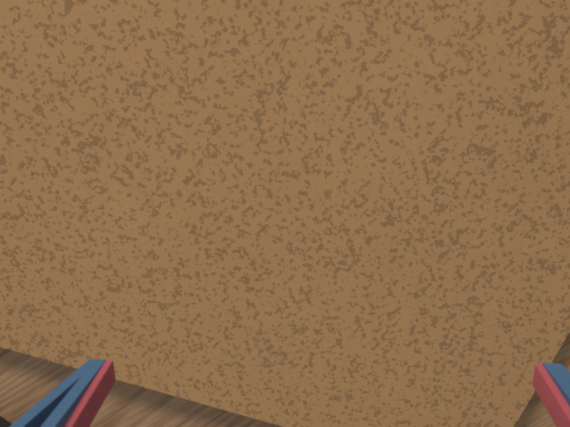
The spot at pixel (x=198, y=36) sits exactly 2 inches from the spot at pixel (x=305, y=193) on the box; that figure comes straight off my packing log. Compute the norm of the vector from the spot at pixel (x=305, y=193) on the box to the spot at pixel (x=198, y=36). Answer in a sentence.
Going straight from the spot at pixel (x=305, y=193) on the box to the spot at pixel (x=198, y=36) covers 2 inches.

